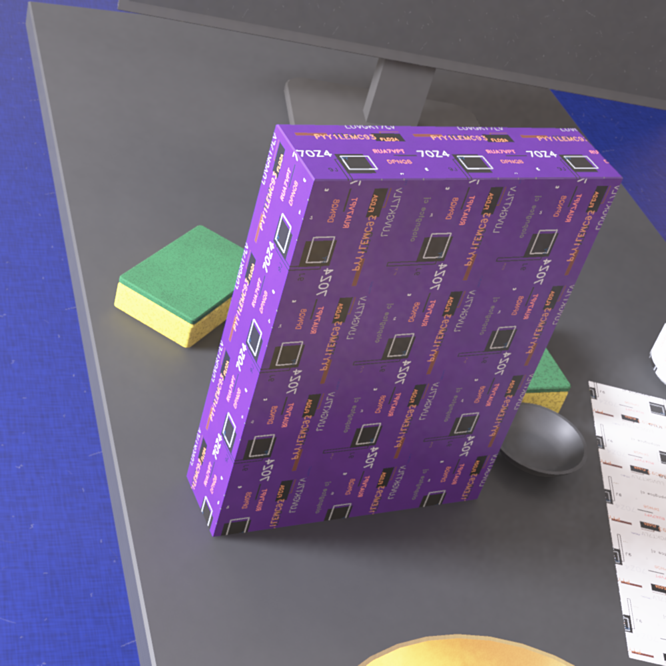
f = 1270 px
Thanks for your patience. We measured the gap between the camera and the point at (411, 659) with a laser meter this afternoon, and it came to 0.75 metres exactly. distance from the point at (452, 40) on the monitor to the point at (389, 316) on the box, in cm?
58.4 centimetres
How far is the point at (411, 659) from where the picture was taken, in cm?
75 centimetres
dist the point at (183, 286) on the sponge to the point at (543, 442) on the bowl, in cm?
30.6 centimetres
